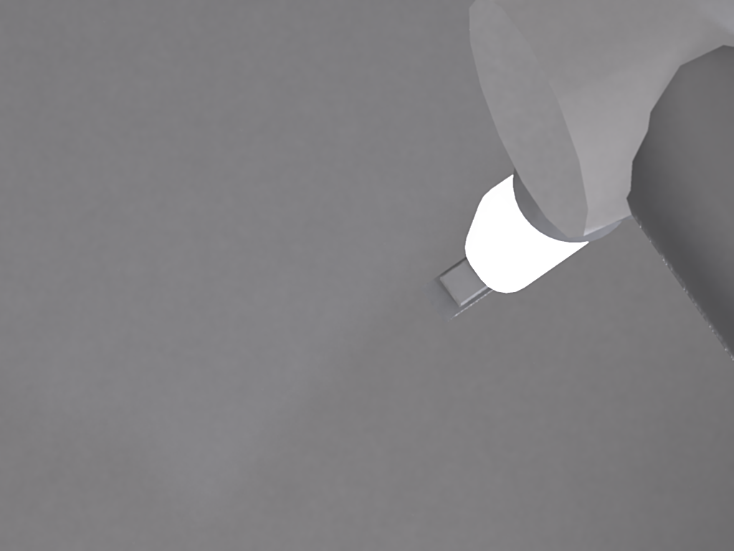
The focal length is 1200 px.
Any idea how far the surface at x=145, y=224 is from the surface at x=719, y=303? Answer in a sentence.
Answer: Measured point to point, the surface at x=145, y=224 and the surface at x=719, y=303 are 50.4 inches apart.
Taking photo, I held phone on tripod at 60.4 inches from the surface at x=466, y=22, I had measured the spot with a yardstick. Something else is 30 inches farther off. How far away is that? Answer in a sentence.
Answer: Going by the figure you gave, it's 90.4 inches.
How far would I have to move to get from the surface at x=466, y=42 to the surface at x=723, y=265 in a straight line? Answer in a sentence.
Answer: The 3D distance between the surface at x=466, y=42 and the surface at x=723, y=265 comes to 51.8 inches.
